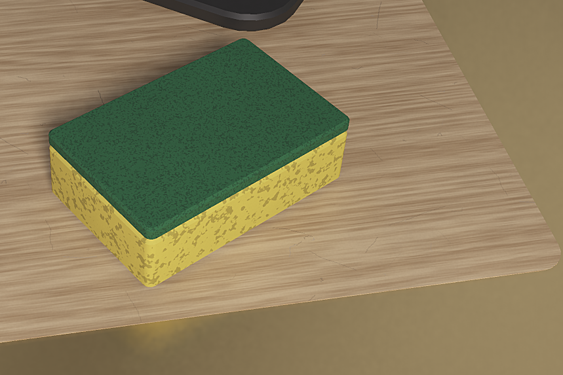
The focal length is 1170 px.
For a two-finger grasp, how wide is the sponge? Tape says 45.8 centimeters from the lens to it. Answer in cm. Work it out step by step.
Distance: about 45.8 cm (given)
Edges: (156, 79), (246, 231)
Size in the image = sqrt((246 - 156)^2 + (231 - 79)^2) = 177 px
Physical size = distance * size in the image / focal length = 45.8 * 177 / 1170 = 6.9 cm
